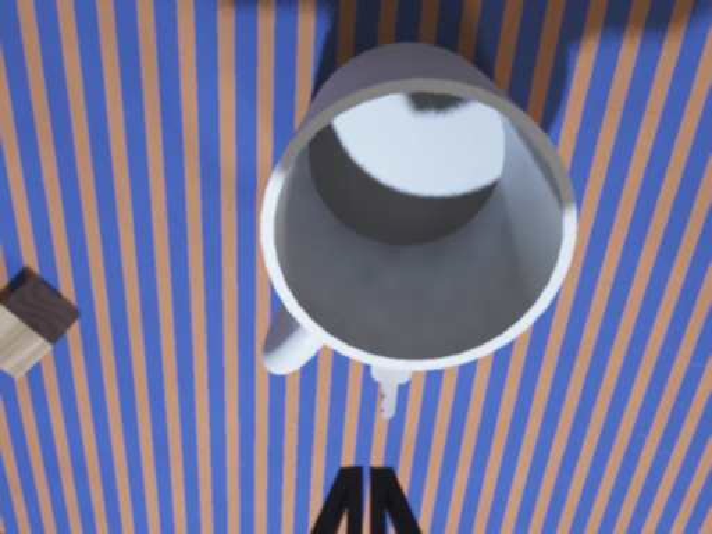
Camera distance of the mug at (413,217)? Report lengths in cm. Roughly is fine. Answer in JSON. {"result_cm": 24}
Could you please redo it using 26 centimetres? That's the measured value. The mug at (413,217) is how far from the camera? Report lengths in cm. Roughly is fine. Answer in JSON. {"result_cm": 26}
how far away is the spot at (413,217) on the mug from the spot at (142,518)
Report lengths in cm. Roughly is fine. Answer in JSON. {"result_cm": 24}
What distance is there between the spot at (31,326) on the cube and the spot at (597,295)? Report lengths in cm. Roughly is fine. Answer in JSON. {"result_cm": 25}
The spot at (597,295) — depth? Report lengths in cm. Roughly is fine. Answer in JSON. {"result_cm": 28}
